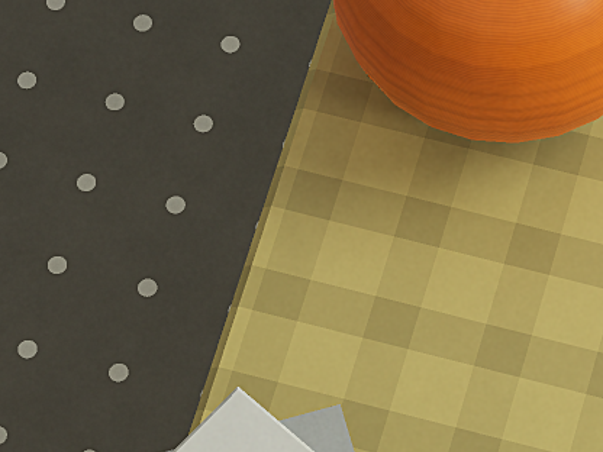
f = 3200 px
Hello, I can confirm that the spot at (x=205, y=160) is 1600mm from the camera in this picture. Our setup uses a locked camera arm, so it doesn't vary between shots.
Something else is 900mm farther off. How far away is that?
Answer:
Going by the figure you gave, it's 2500mm.
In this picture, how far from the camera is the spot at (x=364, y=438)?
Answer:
That's 673mm.
